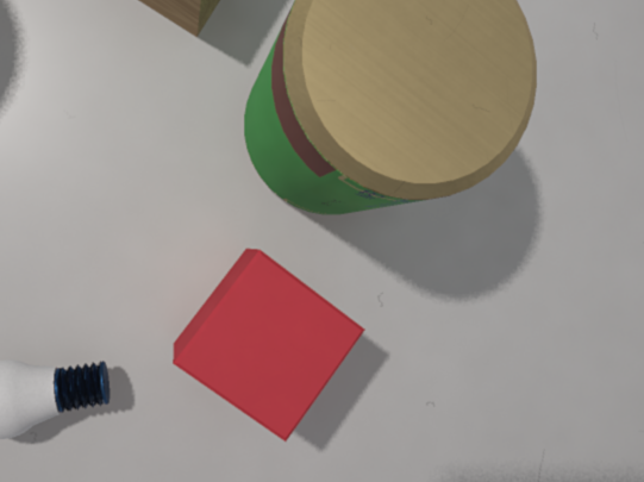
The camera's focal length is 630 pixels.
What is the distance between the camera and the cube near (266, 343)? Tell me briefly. I'd estimate 22 cm.
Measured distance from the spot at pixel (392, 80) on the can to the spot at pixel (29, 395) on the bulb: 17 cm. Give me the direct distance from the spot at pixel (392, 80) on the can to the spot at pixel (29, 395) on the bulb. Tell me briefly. 17 cm, going by the figure you gave.
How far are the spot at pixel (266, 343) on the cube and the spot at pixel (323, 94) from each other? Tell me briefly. It comes to 9.8 cm.
